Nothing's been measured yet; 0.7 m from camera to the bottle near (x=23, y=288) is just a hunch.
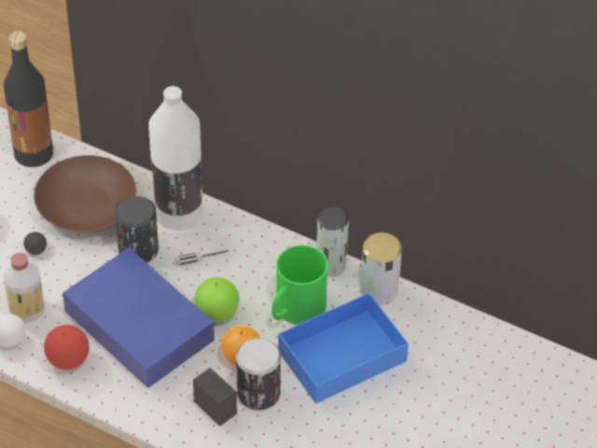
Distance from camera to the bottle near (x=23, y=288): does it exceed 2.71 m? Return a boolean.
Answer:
true
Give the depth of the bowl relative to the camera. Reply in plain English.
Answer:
I'd estimate 3.48 m.
